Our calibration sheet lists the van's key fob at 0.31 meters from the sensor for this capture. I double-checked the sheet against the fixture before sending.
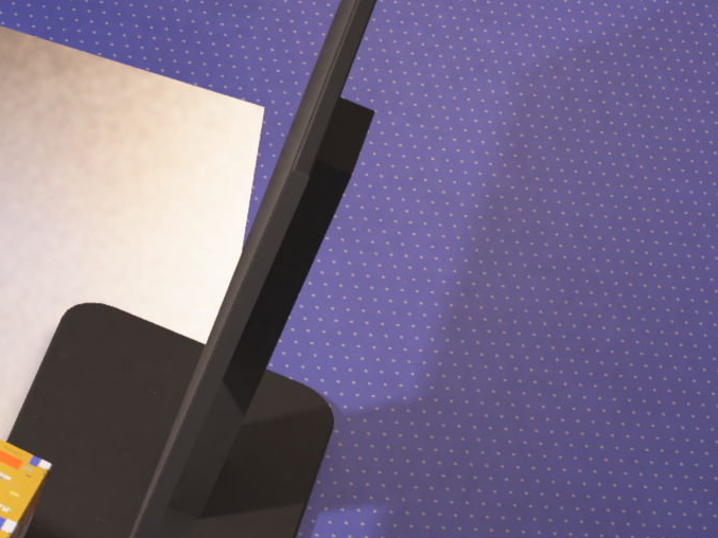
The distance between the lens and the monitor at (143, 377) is 2.07 meters.
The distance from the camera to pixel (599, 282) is 2.28 meters.
